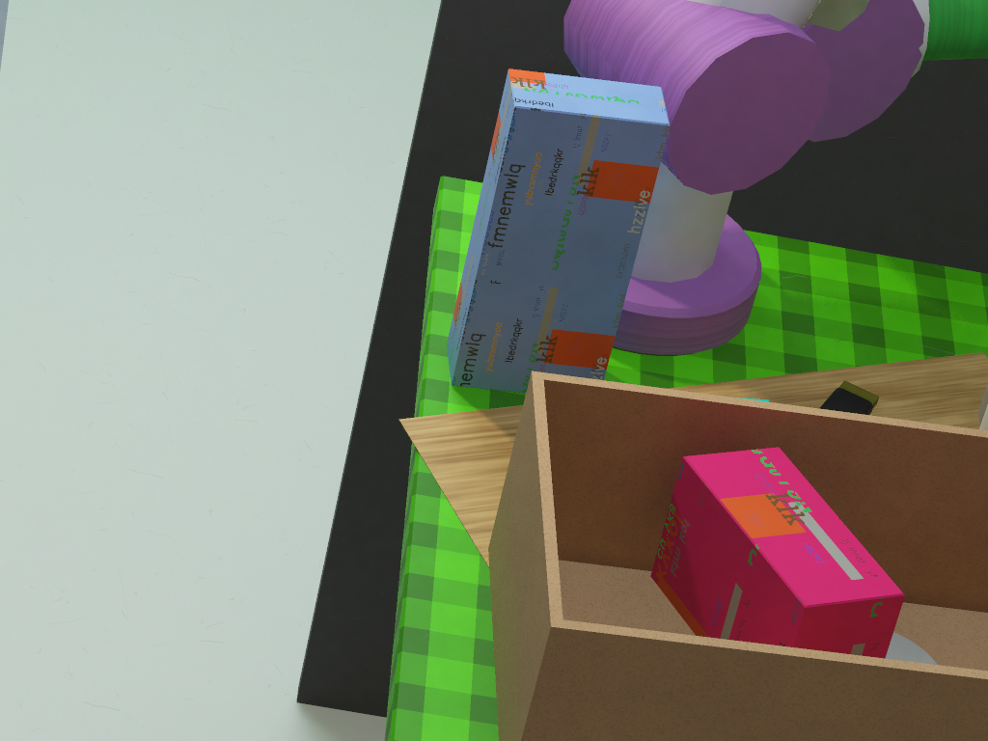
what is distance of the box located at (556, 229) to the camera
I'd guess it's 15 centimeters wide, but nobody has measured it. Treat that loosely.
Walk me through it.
Real size ≈ 9.2 cm
Opposite edges: (474, 218), (635, 254)
Size in pixels = √((635 - 474)² + (254 - 218)²) = 165 px
Focal length ≈ 3400 px
Distance = focal length × real size / size in pixels = 3400 × 9.2 / 165 = 189.6 cm
